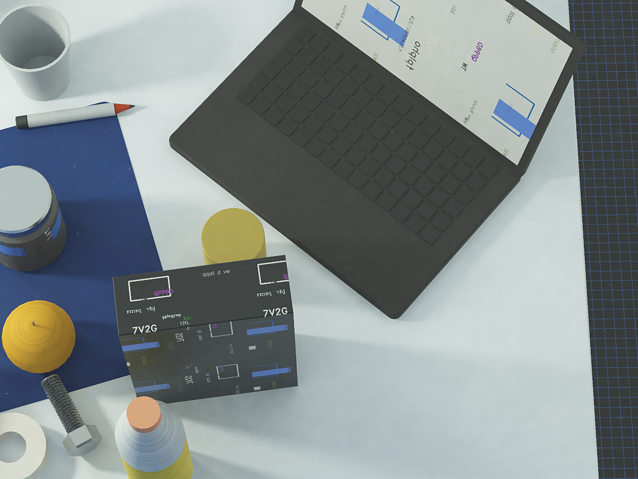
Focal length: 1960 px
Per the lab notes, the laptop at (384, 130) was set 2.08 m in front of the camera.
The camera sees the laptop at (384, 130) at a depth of 2.08 m.
